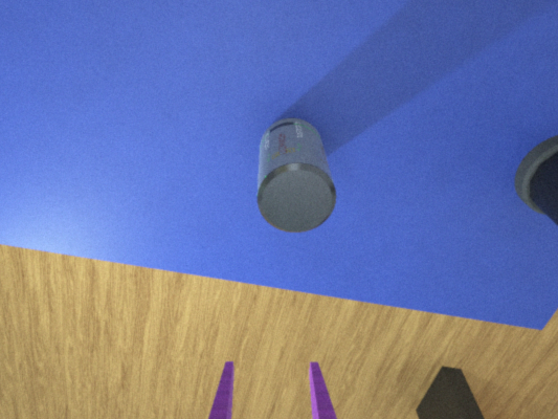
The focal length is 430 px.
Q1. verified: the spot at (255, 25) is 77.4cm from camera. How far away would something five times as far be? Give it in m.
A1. 3.87 m.

